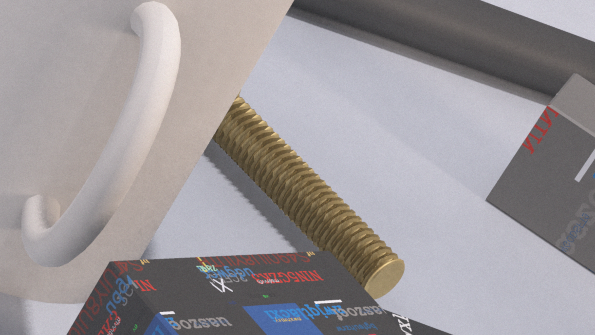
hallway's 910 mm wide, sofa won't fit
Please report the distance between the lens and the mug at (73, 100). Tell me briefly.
Around 676 mm.
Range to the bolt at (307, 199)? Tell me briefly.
It's about 802 mm away.
